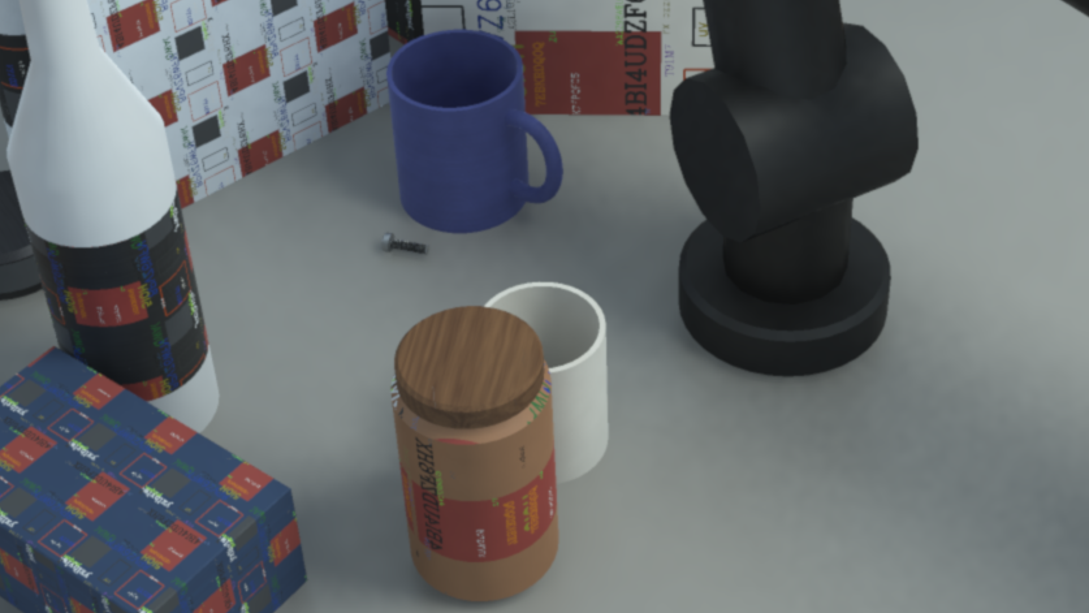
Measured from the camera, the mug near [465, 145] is 1.14 meters away.
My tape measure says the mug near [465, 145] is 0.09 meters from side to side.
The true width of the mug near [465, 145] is 0.09 meters.
